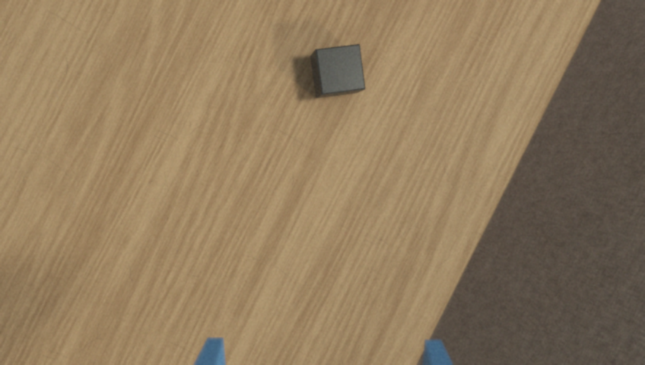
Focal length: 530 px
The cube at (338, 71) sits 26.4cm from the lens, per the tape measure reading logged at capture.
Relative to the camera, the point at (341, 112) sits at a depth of 28.8cm.
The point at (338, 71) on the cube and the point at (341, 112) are 3cm apart.
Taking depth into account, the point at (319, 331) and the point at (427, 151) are 11.7cm apart.
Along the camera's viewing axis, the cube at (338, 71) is 26.4cm out.
